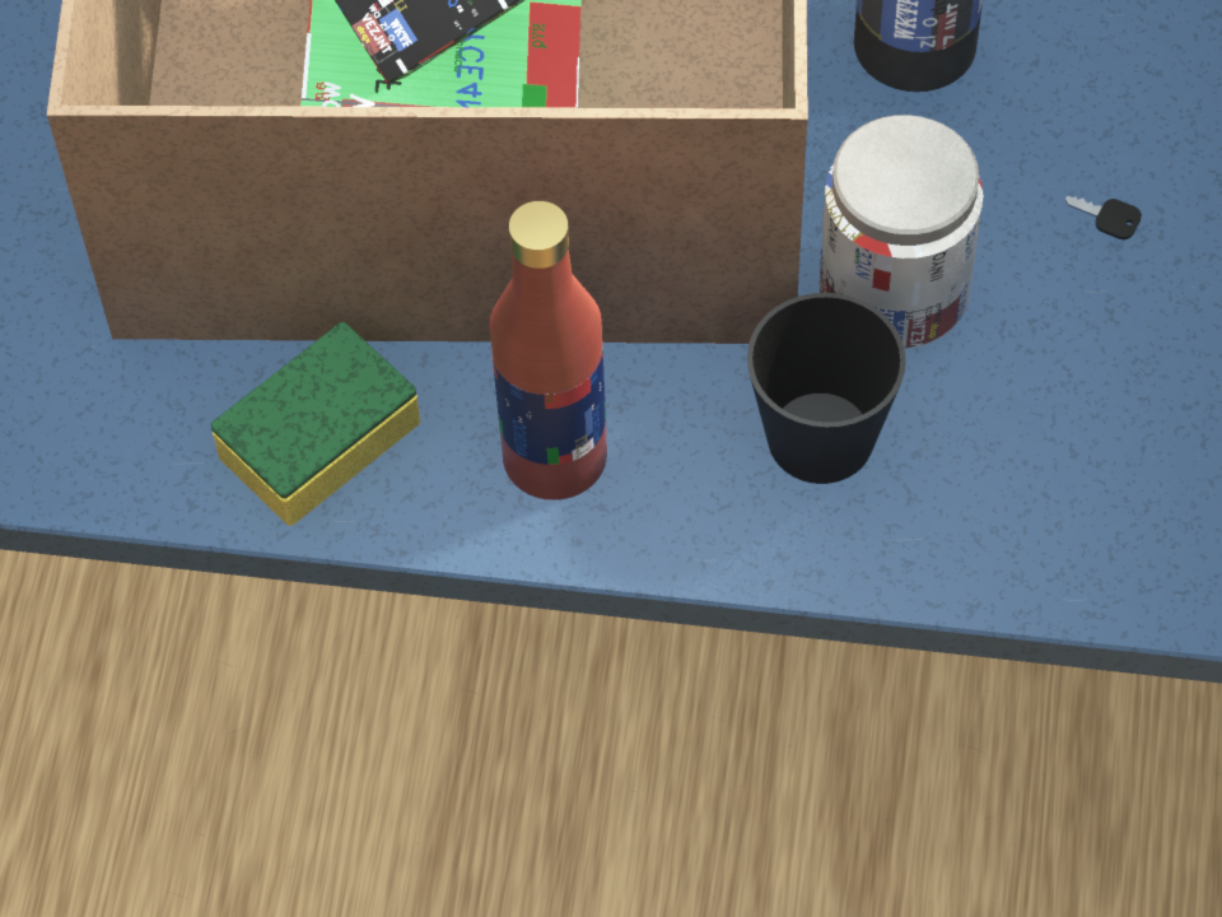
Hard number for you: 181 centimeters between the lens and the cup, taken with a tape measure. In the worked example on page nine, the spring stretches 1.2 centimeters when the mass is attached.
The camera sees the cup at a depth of 181 centimeters.
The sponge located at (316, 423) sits 178 centimeters from the camera.
